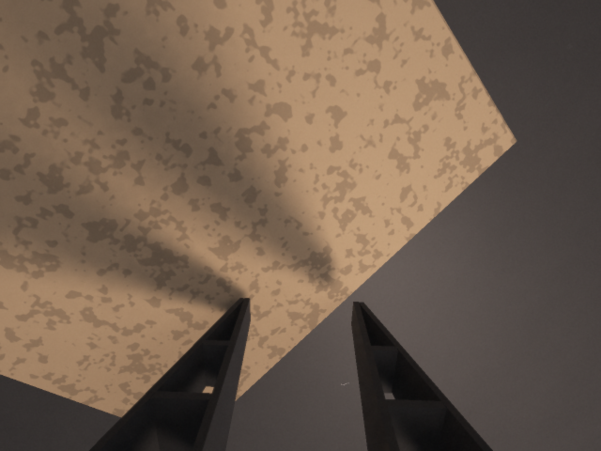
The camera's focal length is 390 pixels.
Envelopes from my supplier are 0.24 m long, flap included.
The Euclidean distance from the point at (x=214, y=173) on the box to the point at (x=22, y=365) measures 0.079 m.
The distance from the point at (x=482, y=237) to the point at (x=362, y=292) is 0.063 m.
